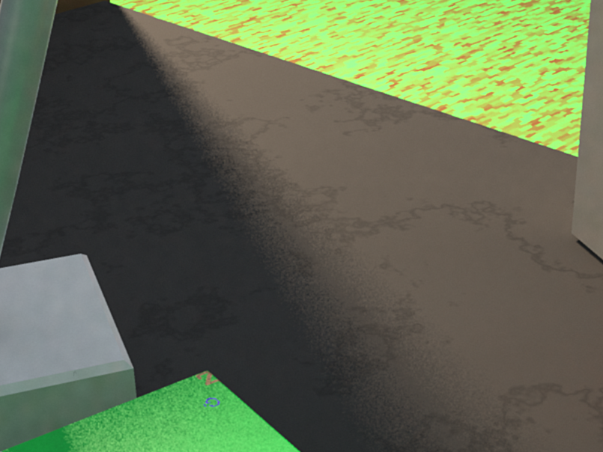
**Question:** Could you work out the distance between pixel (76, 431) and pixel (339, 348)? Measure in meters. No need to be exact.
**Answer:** 0.12 m

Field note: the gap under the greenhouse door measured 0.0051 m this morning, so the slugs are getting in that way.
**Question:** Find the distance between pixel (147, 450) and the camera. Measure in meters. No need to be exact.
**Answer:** 0.28 m

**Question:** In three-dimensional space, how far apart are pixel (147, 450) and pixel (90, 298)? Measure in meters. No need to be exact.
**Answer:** 0.09 m

